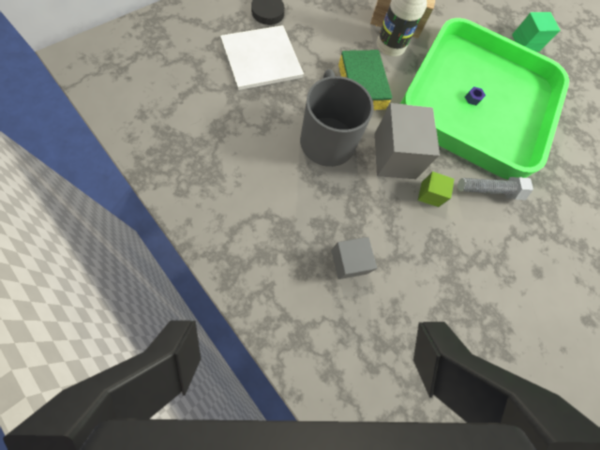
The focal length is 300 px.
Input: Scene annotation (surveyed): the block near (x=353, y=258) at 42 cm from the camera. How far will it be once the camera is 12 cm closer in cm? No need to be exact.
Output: 30 cm
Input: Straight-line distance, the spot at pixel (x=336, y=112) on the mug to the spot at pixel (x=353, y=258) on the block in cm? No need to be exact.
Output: 26 cm
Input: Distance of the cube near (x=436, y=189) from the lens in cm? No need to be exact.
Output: 48 cm
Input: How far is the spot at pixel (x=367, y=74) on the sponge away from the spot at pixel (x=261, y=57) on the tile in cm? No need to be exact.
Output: 20 cm
